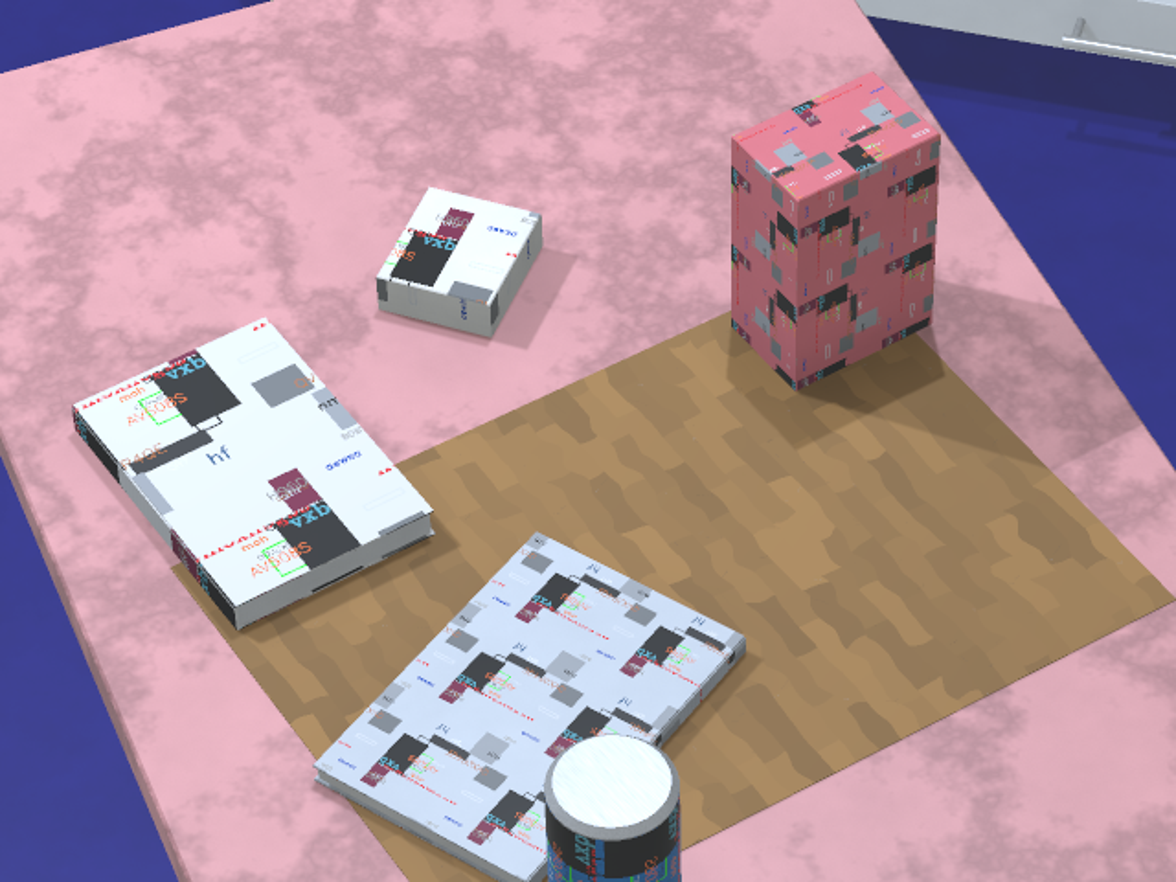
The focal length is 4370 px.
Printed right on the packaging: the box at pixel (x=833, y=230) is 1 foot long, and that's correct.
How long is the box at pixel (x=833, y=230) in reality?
1 foot
